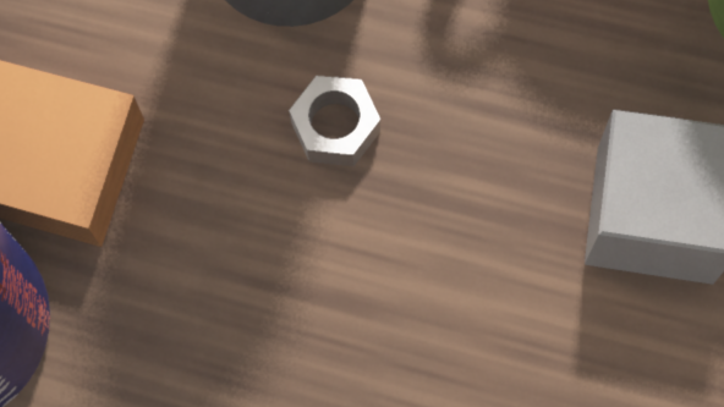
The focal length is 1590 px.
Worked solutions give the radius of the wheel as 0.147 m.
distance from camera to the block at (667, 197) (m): 0.484
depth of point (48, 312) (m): 0.508
